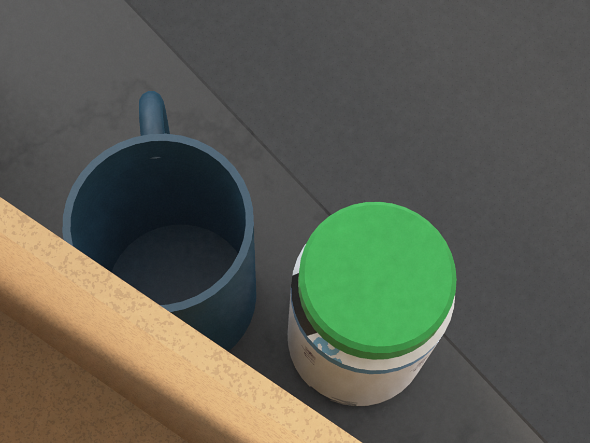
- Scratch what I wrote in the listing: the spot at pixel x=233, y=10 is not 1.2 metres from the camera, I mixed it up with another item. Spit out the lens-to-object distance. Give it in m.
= 1.498
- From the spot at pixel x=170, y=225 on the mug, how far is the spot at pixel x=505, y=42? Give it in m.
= 1.09
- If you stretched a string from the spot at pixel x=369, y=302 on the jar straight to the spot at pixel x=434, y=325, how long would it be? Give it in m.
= 0.025
